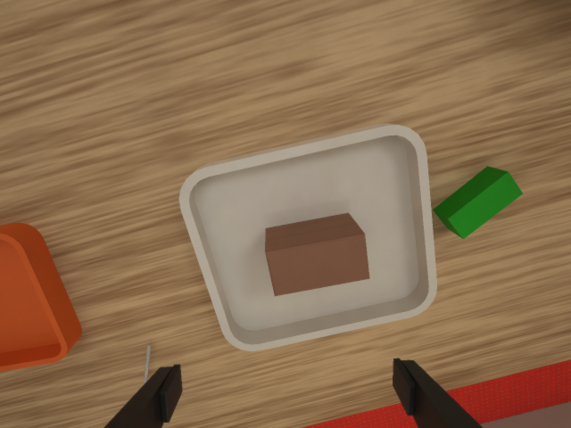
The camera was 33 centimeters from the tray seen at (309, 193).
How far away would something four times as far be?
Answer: 132 centimeters.
